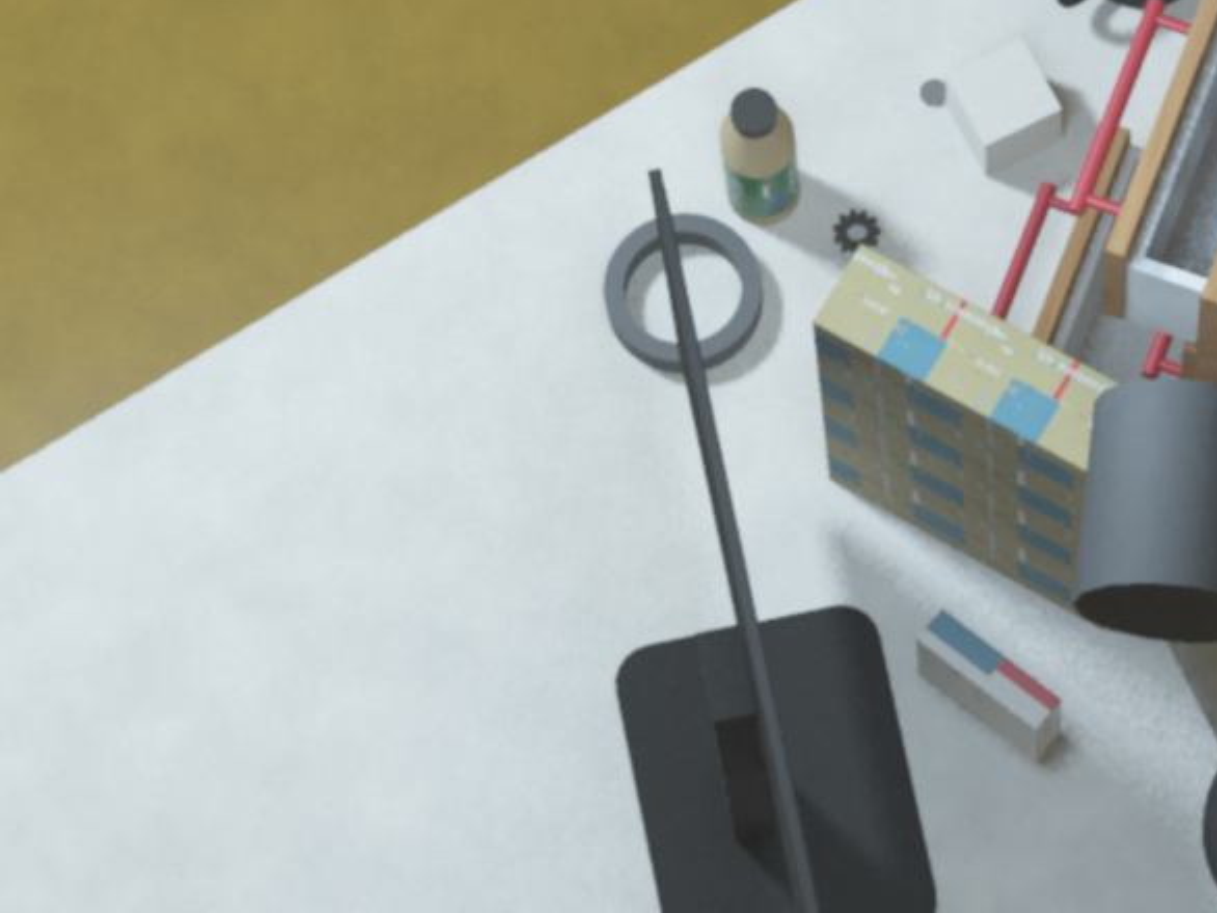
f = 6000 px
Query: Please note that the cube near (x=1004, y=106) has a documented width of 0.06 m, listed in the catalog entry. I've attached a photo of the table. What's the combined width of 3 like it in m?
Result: 0.18 m
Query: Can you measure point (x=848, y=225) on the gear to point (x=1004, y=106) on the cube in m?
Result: Around 0.12 m
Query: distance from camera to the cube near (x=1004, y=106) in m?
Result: Around 3.68 m
